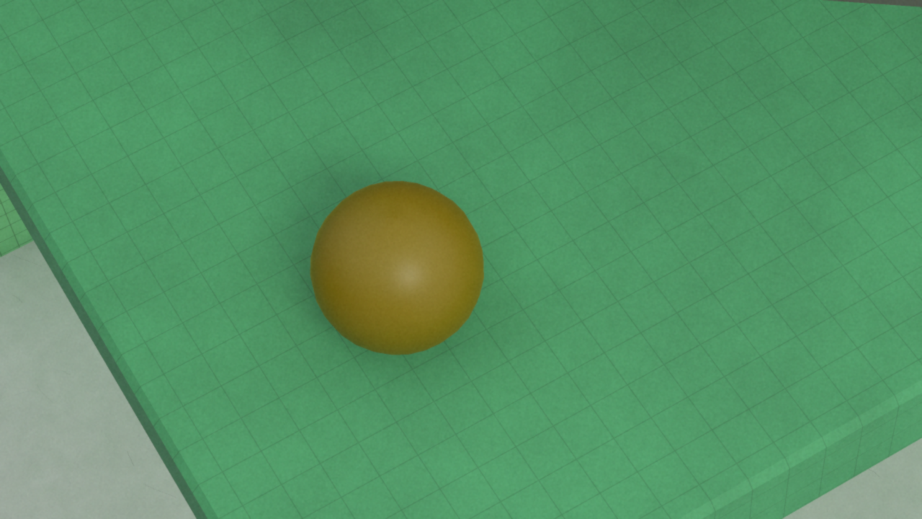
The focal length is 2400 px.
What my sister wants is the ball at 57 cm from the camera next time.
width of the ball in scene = 3.9 cm
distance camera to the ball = 53.1 cm
